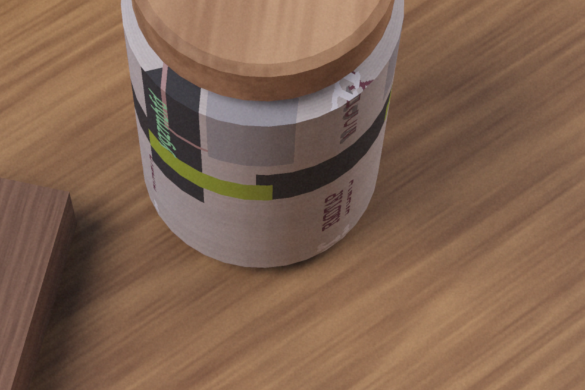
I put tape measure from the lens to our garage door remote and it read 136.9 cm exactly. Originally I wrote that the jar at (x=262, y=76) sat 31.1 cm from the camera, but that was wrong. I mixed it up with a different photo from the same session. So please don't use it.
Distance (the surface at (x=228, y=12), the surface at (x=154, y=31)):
1.6 cm
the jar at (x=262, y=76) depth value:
34.8 cm
